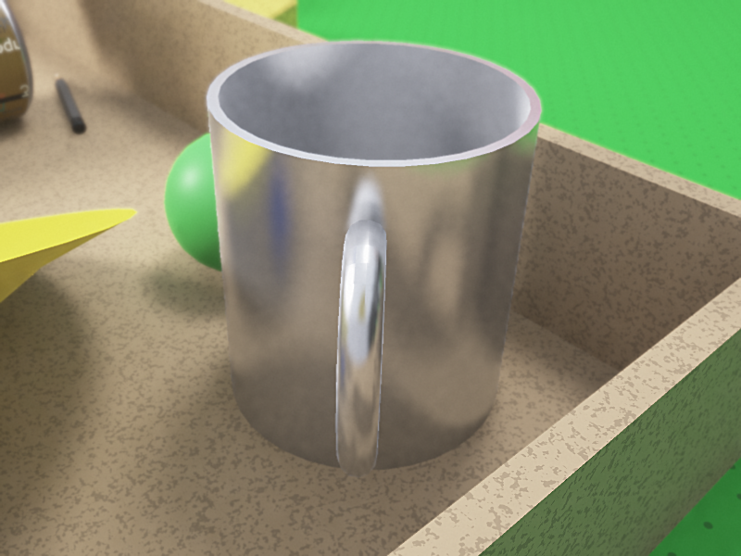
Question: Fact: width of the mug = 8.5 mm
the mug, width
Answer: About 8.5 cm, going by the photo. Is 8.5 mm a typo?

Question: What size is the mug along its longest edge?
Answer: Around 13.4 cm.

